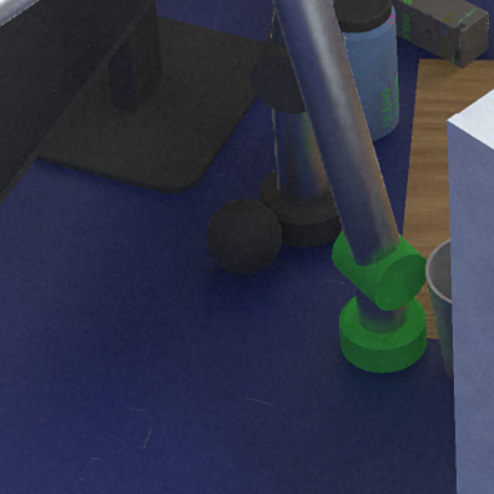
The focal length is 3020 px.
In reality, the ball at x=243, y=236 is 0.06 metres wide.
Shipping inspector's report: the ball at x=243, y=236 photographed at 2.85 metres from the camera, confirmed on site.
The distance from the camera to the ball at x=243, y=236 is 2.85 metres.
